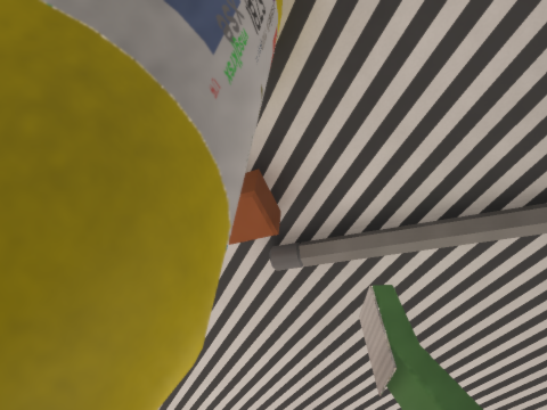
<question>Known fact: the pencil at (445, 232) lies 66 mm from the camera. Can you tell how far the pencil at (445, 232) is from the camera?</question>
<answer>66 mm</answer>
